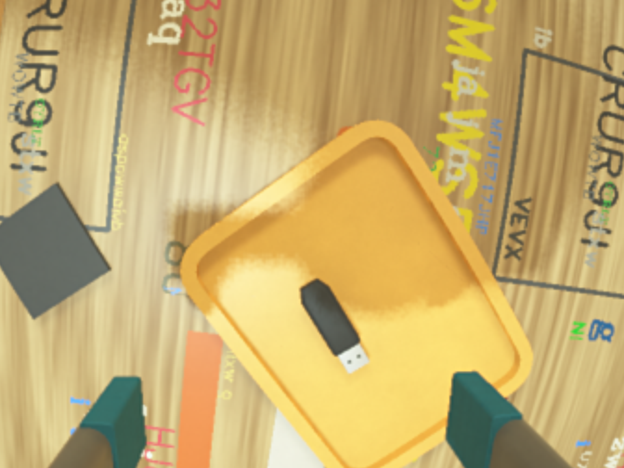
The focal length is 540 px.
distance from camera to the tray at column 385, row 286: 10.1 inches.
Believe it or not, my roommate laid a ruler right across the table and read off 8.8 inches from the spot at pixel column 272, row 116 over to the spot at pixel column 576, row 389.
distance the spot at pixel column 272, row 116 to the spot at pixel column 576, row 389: 8.8 inches.
